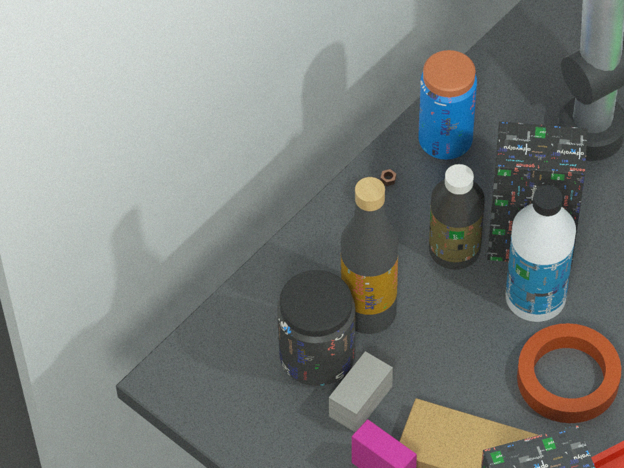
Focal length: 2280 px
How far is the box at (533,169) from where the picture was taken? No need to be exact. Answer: It's roughly 8 ft from the lens.
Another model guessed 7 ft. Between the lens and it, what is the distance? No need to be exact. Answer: Its depth is about 8 ft.
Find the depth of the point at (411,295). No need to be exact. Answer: It's roughly 8 ft from the lens.
